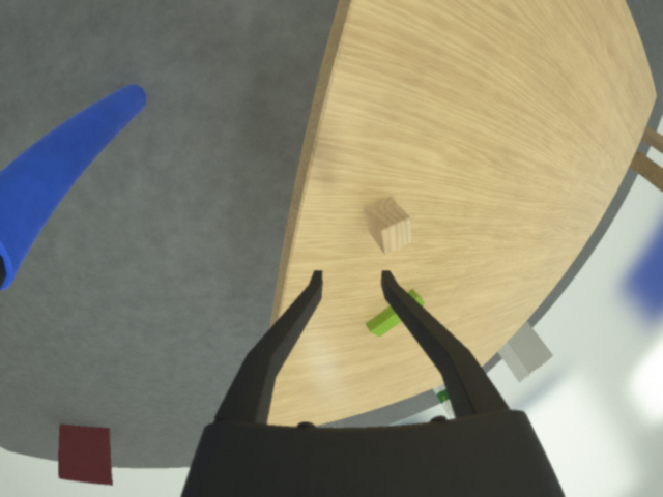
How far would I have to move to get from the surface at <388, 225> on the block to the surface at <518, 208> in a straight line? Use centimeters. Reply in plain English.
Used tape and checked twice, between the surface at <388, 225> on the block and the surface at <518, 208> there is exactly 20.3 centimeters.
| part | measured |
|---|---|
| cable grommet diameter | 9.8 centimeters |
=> The surface at <388, 225> on the block and the surface at <518, 208> are 20.3 centimeters apart.
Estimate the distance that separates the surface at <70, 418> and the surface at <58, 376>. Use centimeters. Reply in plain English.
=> The surface at <70, 418> and the surface at <58, 376> are 68 centimeters apart.
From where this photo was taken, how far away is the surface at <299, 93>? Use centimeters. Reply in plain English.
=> The camera is separated from the surface at <299, 93> by 57.7 centimeters.
